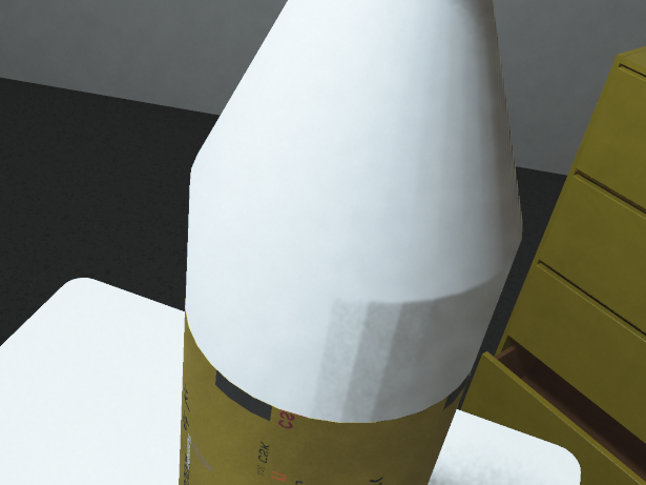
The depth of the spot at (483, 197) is 14 cm.
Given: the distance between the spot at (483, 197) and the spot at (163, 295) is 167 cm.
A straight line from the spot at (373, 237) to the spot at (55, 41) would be 251 cm long.
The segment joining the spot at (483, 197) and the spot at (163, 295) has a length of 167 cm.
